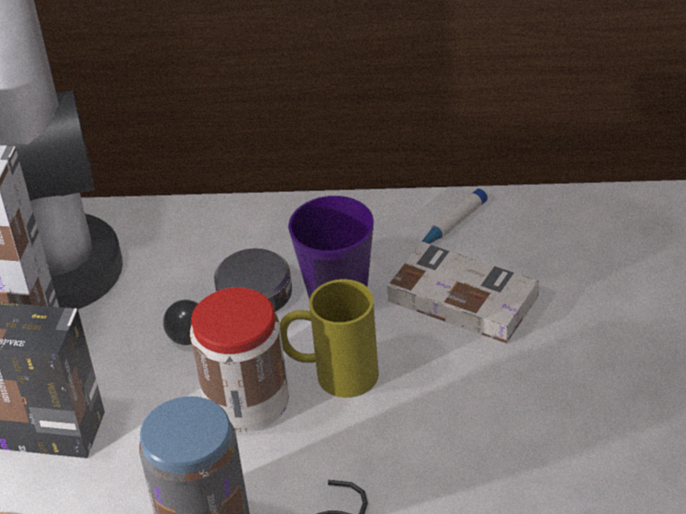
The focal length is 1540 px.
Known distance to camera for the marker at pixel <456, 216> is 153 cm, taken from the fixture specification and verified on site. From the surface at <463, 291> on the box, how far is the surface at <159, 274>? 30 cm
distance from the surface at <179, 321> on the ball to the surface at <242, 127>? 46 cm
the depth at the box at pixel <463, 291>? 144 cm
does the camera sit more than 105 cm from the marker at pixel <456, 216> Yes
